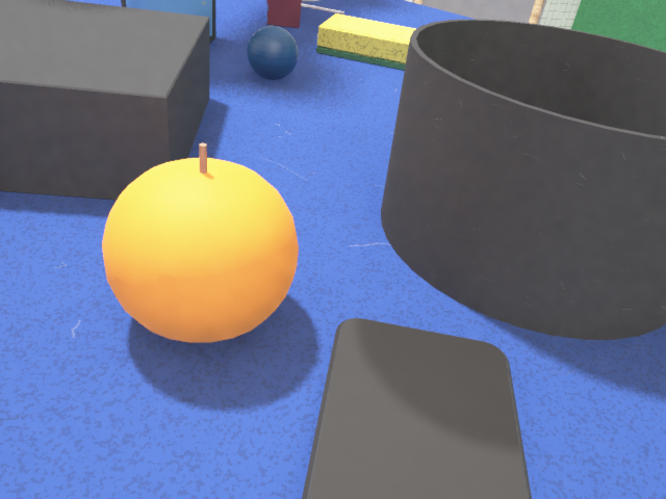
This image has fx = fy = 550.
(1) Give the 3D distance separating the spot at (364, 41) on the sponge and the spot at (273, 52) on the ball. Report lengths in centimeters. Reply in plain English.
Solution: Straight-line distance, the spot at (364, 41) on the sponge to the spot at (273, 52) on the ball: 13cm.
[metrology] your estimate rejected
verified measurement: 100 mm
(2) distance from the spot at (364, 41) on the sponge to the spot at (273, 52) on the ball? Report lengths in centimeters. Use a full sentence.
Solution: The direct distance between the spot at (364, 41) on the sponge and the spot at (273, 52) on the ball works out to 10cm.
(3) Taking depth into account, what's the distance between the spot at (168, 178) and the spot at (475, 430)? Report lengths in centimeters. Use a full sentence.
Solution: Taking depth into account, the spot at (168, 178) and the spot at (475, 430) are 10.3cm apart.
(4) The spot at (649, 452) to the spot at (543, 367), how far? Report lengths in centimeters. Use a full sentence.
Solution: Measured point to point, the spot at (649, 452) and the spot at (543, 367) are 3.6cm apart.
